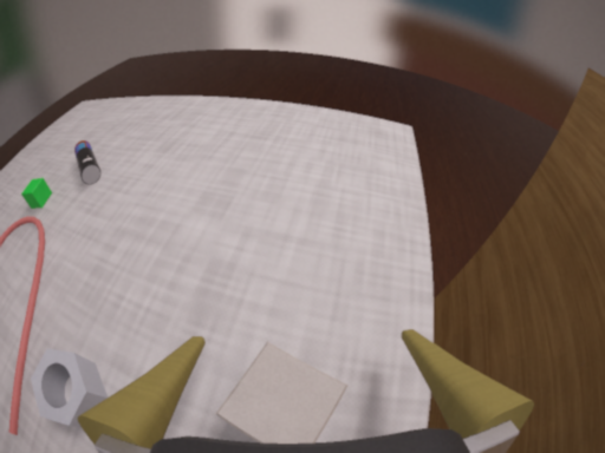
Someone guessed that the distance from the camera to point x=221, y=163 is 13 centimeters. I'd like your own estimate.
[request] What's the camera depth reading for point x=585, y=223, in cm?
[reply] Approximately 17.8 cm
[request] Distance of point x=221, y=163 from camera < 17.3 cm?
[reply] Nope
